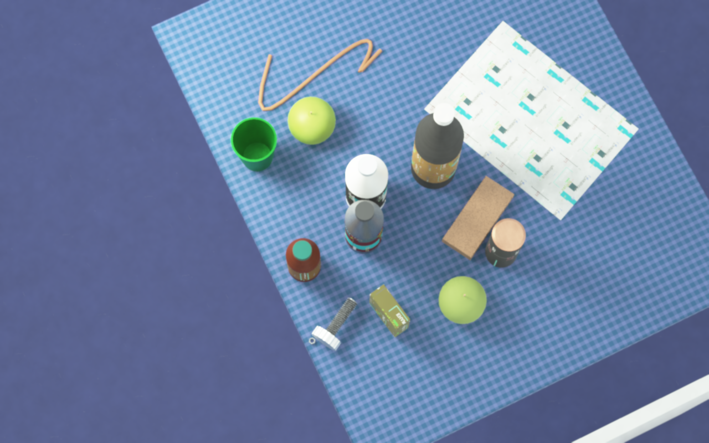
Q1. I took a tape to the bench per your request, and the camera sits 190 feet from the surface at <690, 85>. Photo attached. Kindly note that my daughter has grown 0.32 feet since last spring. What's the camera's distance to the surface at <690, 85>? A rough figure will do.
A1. About 12 feet, going by the photo. Is 190 feet a typo?

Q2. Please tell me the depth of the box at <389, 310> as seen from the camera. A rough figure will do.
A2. ~8 feet.

